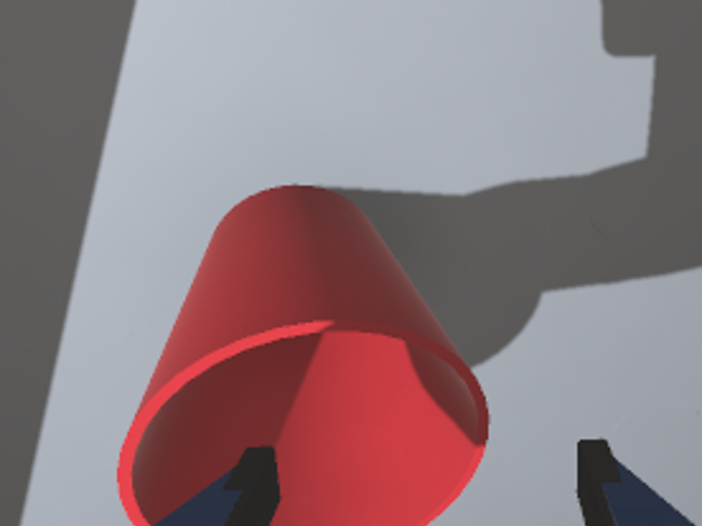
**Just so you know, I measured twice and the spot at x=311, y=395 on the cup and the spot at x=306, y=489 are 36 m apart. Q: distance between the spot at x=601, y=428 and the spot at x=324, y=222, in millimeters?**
Approximately 227 mm.

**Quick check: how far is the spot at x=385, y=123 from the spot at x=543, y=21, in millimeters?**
It comes to 67 mm.

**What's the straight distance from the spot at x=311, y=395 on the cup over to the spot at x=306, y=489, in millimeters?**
That 36 m doesn't fit this picture. I'd estimate 36 mm.

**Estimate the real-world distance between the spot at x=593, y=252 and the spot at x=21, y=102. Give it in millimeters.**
They're about 221 mm apart.

